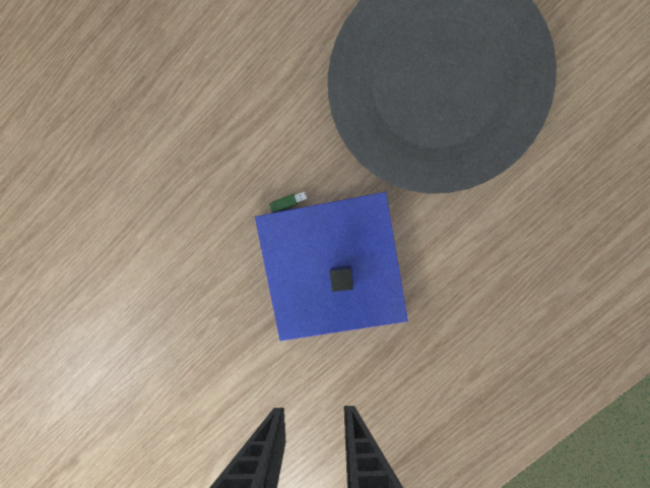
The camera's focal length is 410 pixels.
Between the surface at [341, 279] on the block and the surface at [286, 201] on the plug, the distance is 11 centimetres.
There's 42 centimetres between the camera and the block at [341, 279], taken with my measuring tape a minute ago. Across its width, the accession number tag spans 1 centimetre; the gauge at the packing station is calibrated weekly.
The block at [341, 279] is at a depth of 42 centimetres.
